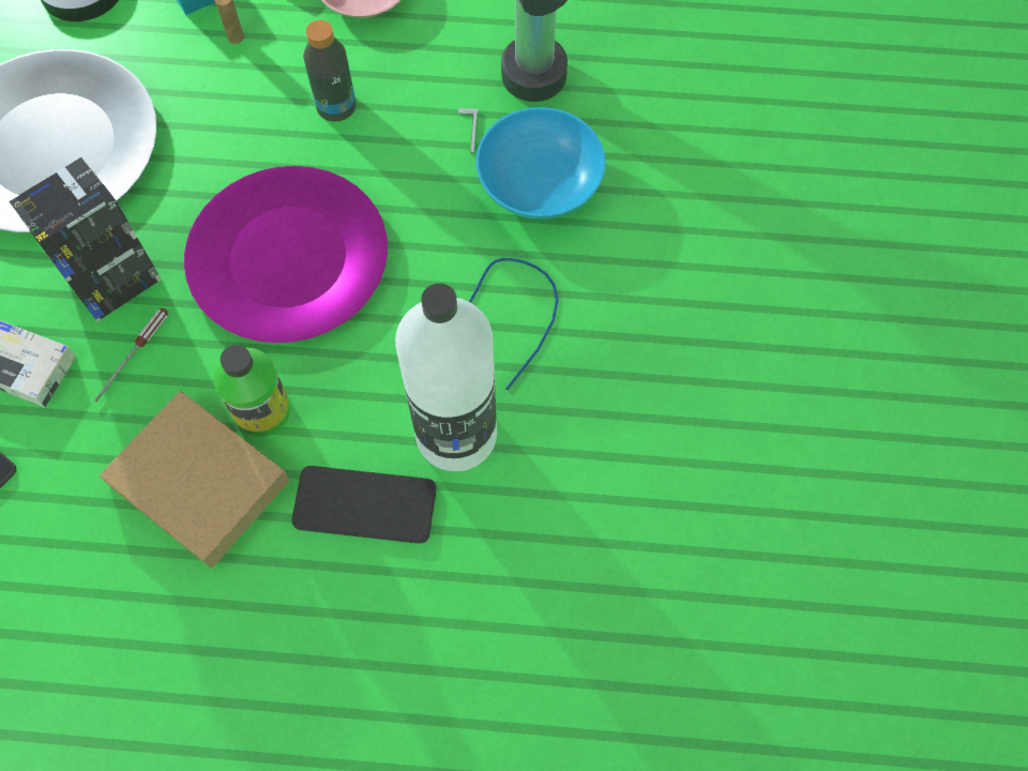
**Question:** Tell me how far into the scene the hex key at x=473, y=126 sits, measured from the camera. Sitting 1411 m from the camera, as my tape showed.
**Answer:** That 1411 m doesn't fit this picture. I'd estimate 1411 millimetres.

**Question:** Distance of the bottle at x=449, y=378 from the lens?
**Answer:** approx. 1024 millimetres

